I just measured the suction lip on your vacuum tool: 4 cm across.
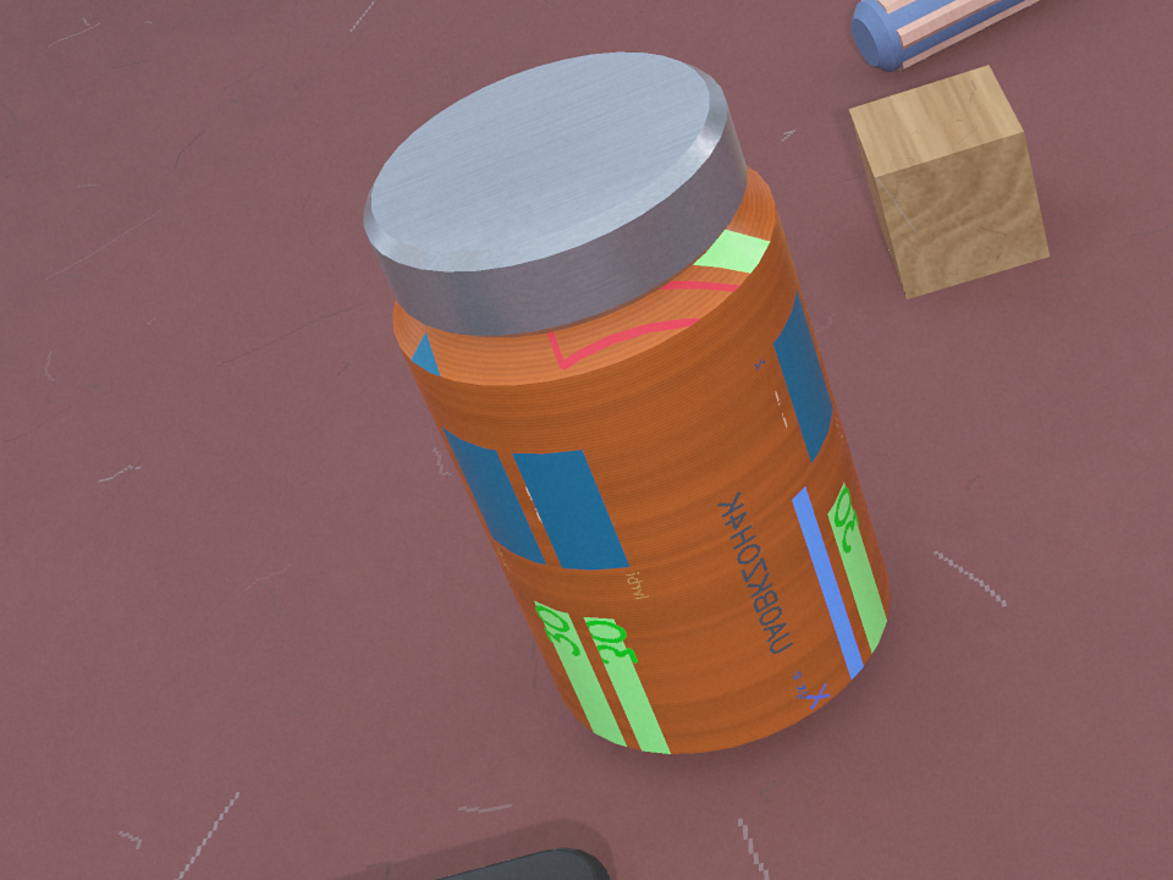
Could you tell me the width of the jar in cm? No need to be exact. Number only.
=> 6
